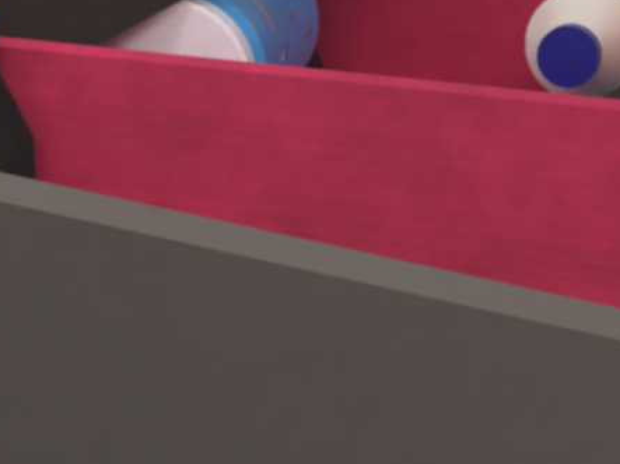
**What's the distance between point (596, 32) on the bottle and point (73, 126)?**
It comes to 27 centimetres.

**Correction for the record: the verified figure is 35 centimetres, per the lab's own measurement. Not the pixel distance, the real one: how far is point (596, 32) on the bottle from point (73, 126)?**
Straight line: 35 centimetres.

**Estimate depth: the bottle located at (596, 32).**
It's 215.7 centimetres away.

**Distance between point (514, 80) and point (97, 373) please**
Straight line: 117.8 centimetres.

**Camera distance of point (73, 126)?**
202.9 centimetres from the camera.

